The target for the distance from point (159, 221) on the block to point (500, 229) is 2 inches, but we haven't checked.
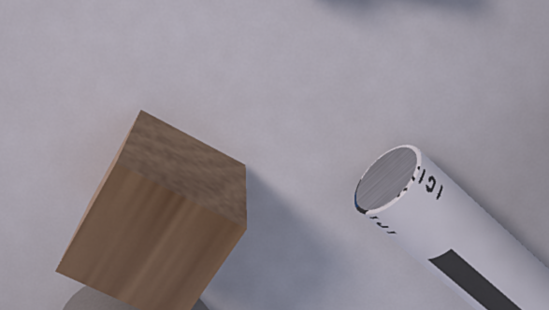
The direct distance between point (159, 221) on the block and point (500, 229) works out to 3 inches.
